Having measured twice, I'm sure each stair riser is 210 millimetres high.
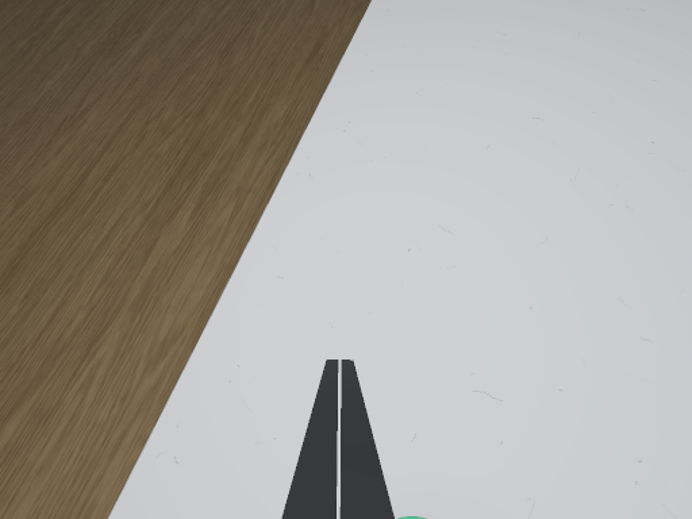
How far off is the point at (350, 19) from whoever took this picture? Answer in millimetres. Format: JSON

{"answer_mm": 2069}

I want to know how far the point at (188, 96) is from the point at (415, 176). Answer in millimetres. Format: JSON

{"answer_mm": 1705}

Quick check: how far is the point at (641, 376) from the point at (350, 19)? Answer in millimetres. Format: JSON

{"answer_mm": 1982}

